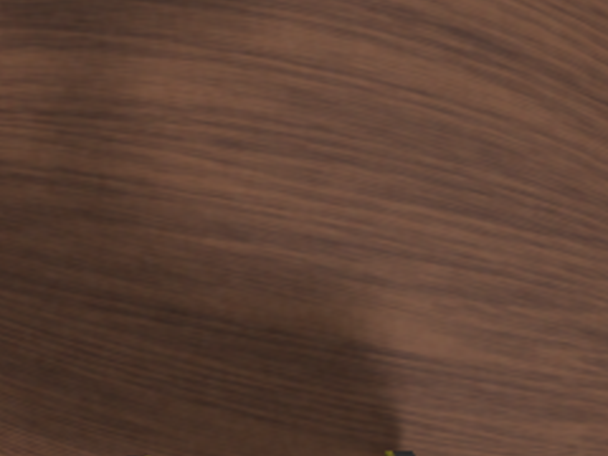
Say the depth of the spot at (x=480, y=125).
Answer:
Maybe 0.114 metres.
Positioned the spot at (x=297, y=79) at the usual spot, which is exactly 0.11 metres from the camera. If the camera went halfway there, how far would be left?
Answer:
That comes to 0.055 metres.
